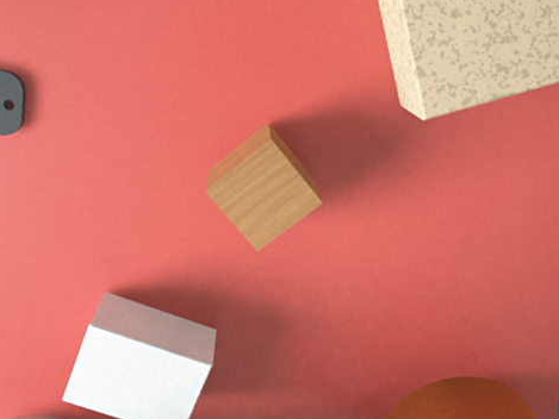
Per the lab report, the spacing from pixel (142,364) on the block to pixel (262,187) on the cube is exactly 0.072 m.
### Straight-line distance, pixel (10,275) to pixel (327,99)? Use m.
0.125 m.

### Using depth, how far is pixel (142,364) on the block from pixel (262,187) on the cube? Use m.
0.072 m.

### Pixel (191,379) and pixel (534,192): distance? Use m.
0.132 m.

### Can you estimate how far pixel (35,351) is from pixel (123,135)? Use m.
0.089 m.

